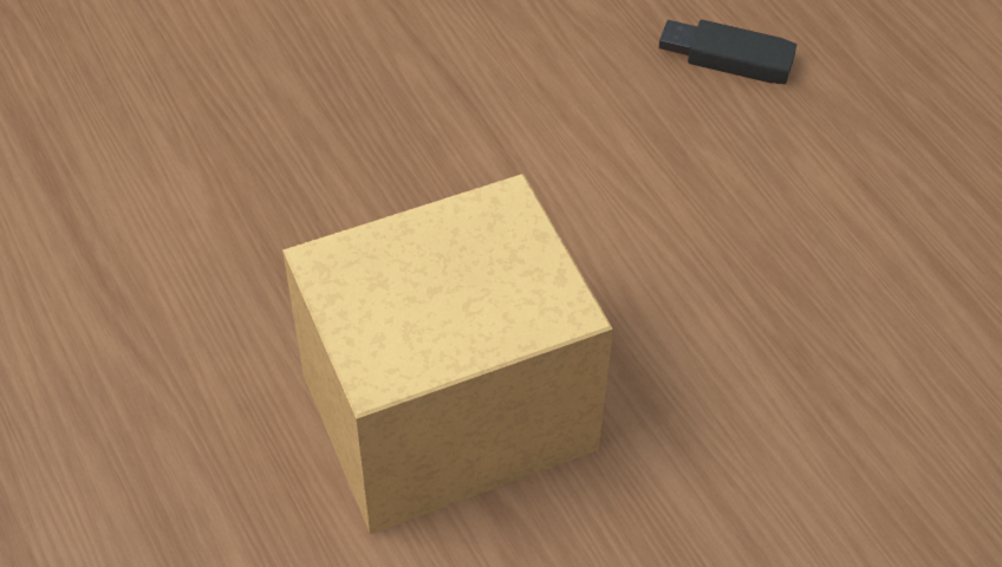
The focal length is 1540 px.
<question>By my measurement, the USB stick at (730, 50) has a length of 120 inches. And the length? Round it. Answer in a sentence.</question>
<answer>About 2 inches, going by the photo. Is 120 inches a typo?</answer>
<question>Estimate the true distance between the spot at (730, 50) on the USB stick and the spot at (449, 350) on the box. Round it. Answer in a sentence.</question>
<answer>That's roughly 8 inches.</answer>
